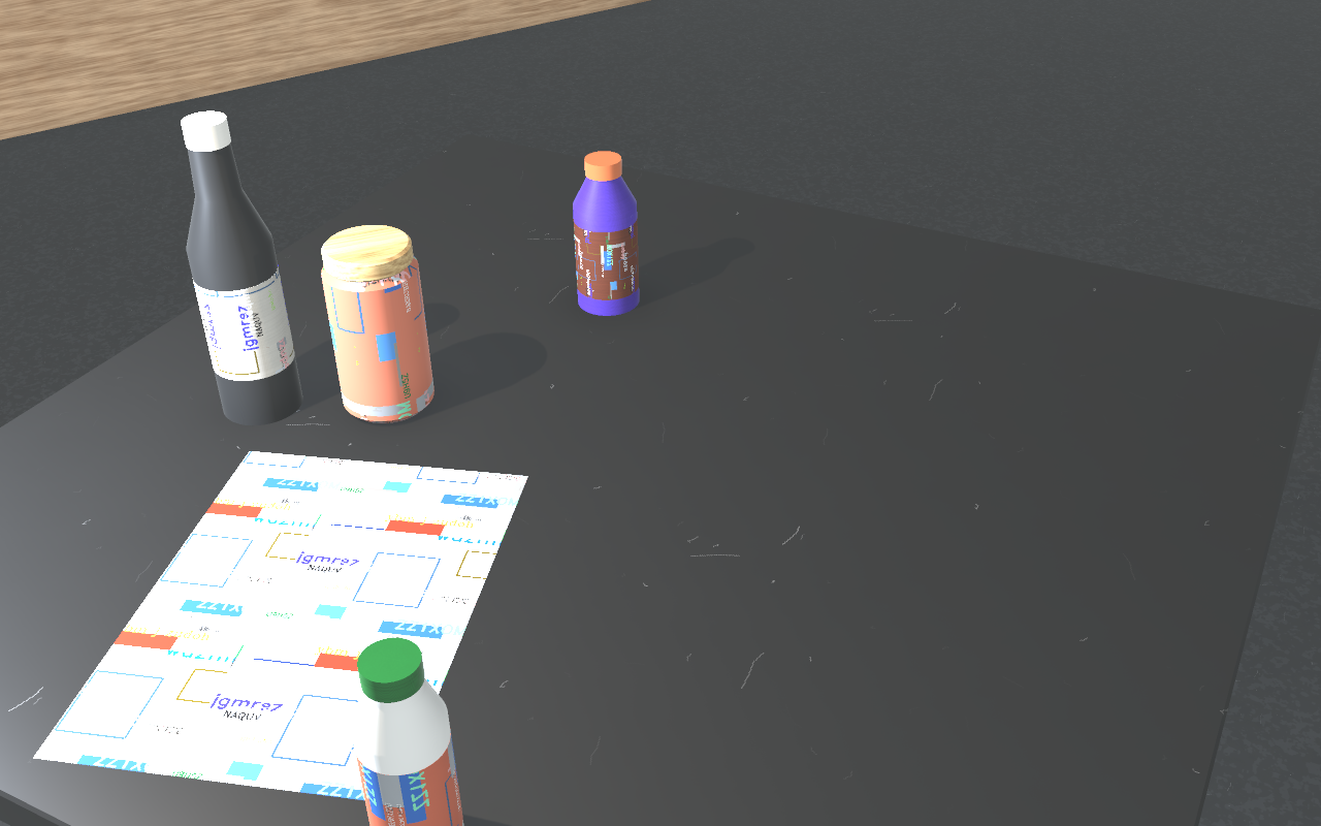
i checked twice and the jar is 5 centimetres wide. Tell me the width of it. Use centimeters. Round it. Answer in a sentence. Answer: You said it's 5 centimetres.
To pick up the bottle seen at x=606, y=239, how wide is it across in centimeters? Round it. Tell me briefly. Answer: 4 centimetres
